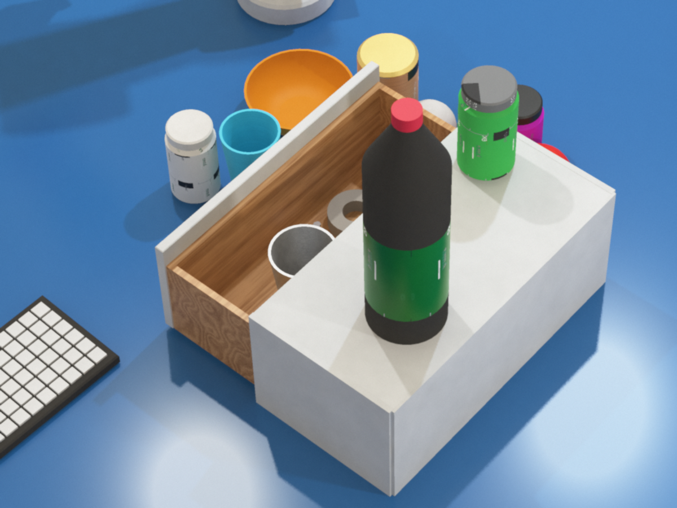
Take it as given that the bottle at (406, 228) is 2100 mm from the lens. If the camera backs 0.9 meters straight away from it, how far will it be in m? It works out to 3 meters.
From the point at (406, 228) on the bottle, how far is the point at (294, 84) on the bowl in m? The distance from the point at (406, 228) on the bottle to the point at (294, 84) on the bowl is 0.64 meters.
